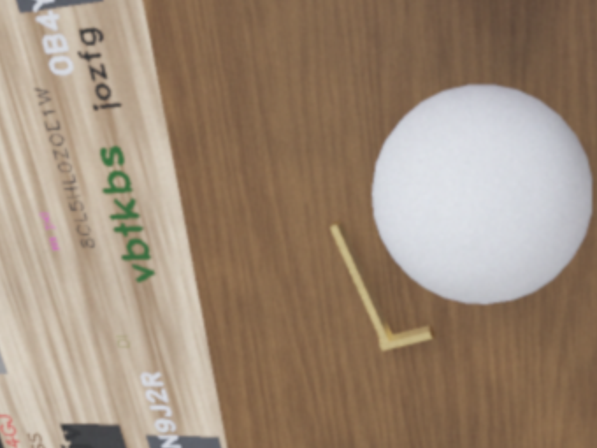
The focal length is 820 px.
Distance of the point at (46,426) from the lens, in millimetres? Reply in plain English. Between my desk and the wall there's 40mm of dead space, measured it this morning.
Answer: The camera sees the point at (46,426) at a depth of 342mm.
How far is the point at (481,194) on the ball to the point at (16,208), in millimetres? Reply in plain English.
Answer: Measured point to point, the point at (481,194) on the ball and the point at (16,208) are 184mm apart.
